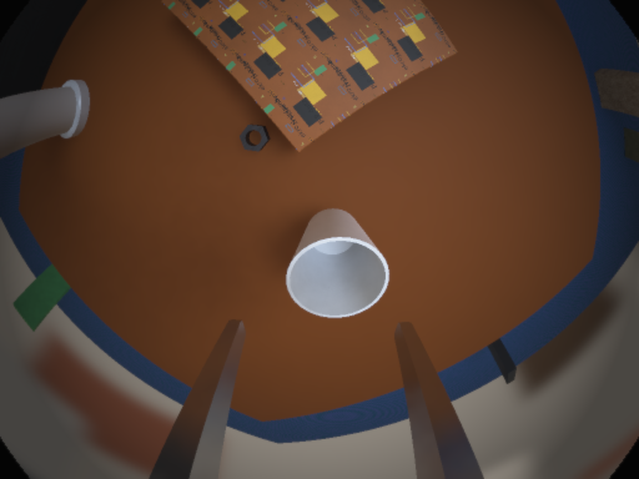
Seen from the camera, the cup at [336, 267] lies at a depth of 265 millimeters.
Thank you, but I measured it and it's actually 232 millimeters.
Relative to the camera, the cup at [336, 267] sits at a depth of 232 millimeters.
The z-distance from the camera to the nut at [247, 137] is 187 millimeters.
